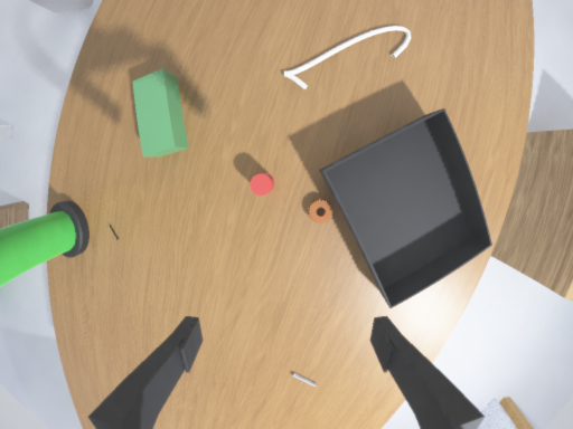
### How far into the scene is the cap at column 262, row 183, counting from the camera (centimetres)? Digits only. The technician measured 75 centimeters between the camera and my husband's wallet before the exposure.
28.1

